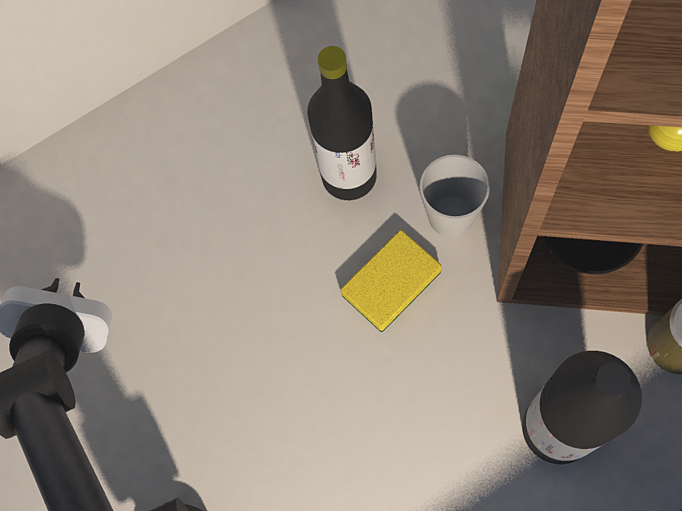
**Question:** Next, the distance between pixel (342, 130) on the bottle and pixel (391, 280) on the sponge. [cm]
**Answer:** 22.1 centimetres

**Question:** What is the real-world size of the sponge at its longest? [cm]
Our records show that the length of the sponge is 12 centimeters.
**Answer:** 12 centimetres

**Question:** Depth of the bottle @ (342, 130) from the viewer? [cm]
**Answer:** 106.4 centimetres

